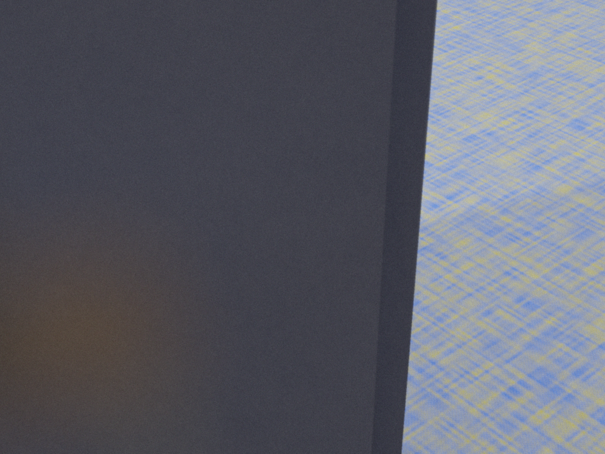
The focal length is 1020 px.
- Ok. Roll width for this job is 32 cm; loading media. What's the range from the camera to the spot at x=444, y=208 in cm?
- Roughly 87.3 cm.
